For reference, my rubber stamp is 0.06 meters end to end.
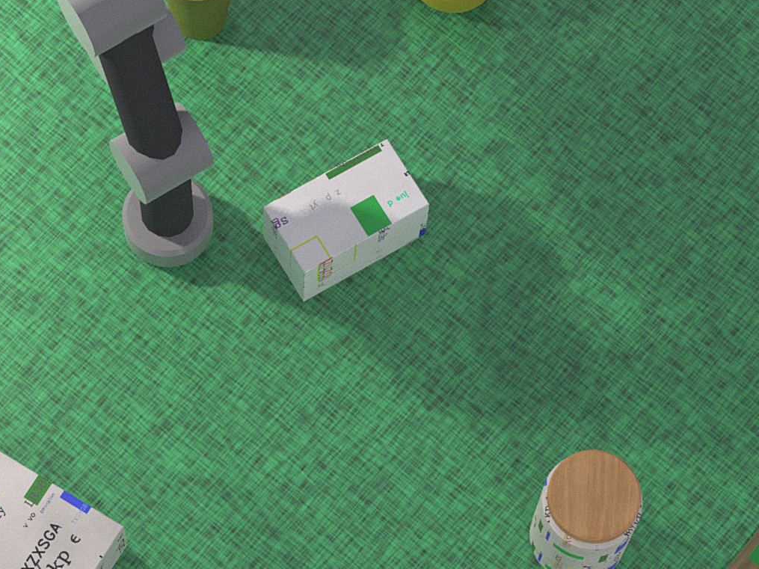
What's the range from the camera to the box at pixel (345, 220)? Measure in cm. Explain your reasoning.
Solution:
True span: about 13.4 cm
Opposite edges: (277, 257), (414, 181)
Apparent span = sqrt((414 - 277)^2 + (257 - 181)^2) = 157 px
Focal length: about 2910 px
Depth = focal length * true span / apparent span = 2910 * 13.4 / 157 = 248.4 cm
